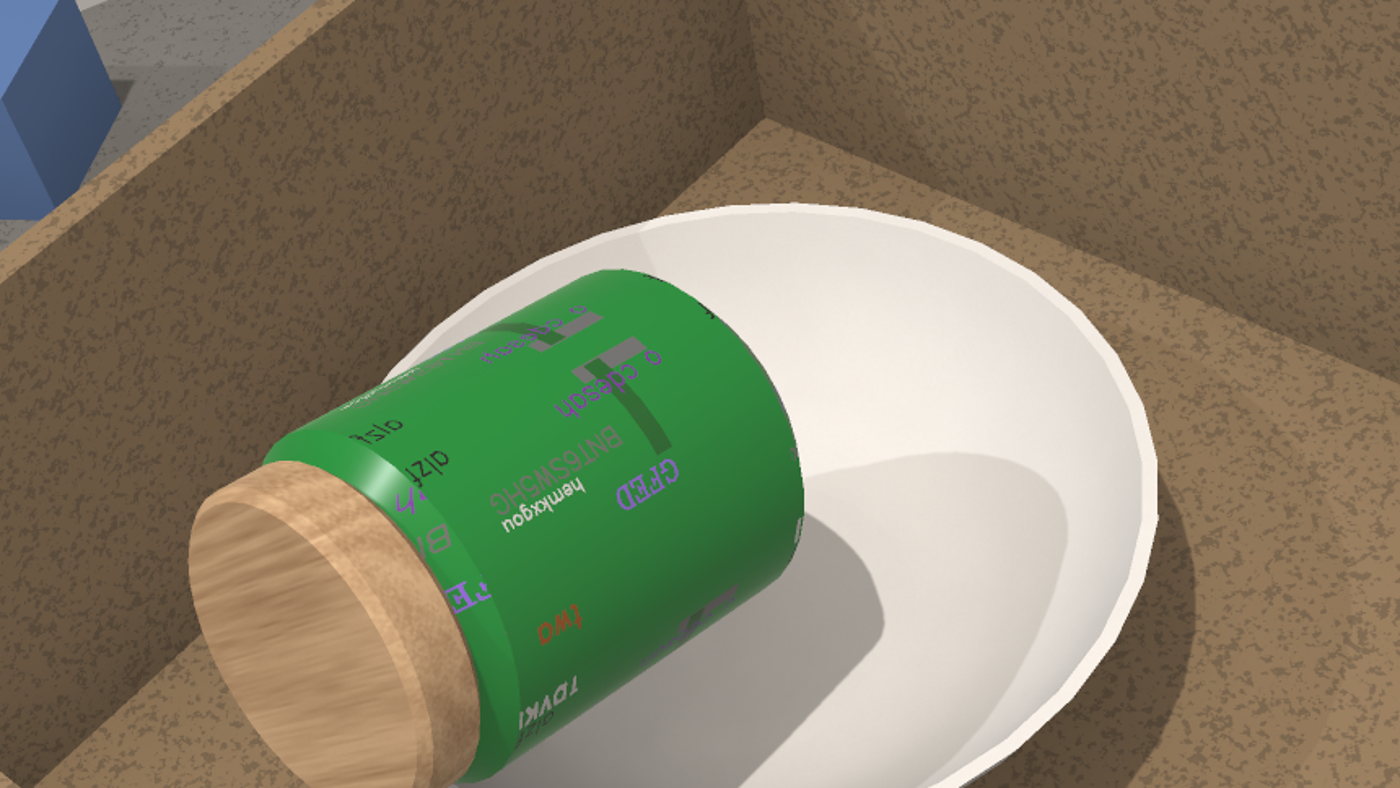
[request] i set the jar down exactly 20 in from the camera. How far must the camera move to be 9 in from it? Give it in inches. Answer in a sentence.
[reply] It works out to 11 in.
